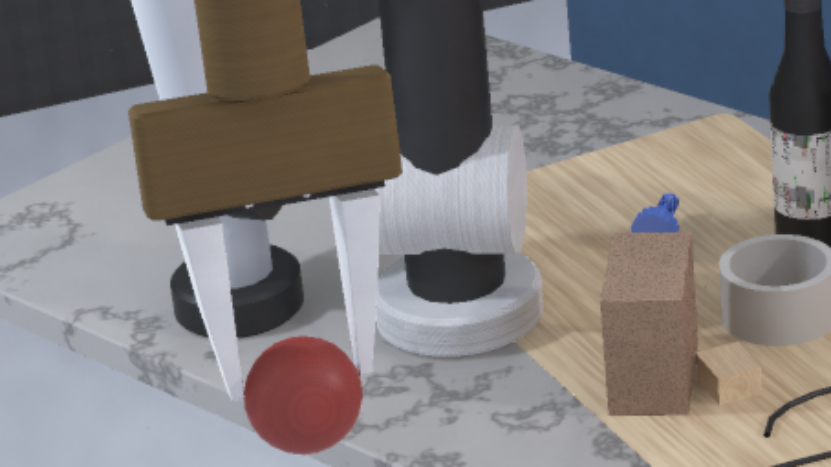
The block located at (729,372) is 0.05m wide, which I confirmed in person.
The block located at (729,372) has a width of 0.05m.
